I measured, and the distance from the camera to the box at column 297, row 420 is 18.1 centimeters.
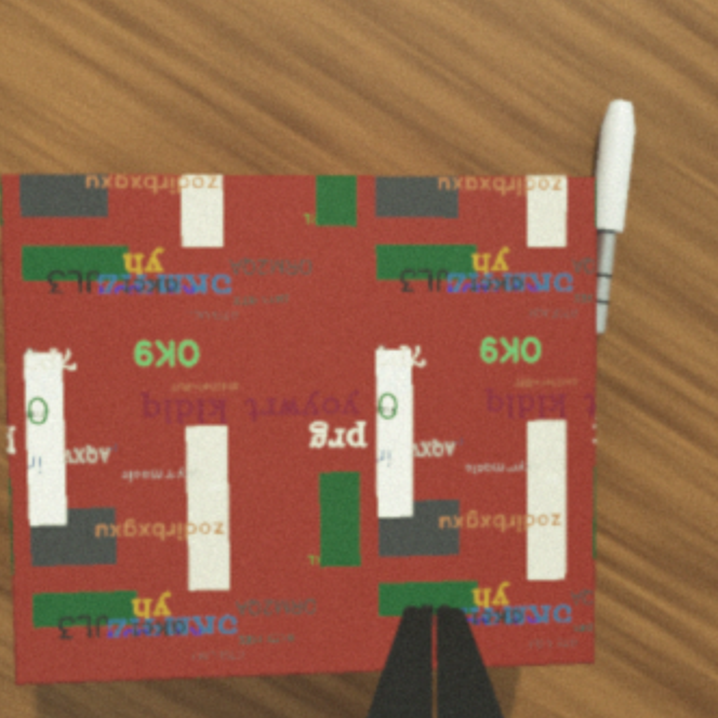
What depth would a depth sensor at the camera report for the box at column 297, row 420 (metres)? 0.181 m
